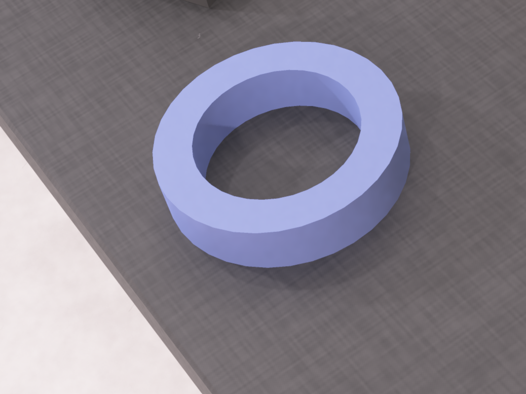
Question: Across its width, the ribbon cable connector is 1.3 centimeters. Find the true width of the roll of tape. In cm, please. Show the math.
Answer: Distance from the camera: about 66.6 cm
Endpoints: (158, 182), (405, 127)
Span in pixels = sqrt((405 - 158)^2 + (182 - 127)^2) = 253 px
Focal length: about 1540 px
True span = distance from the camera * span in pixels / focal length = 66.6 * 253 / 1540 = 10.9 cm
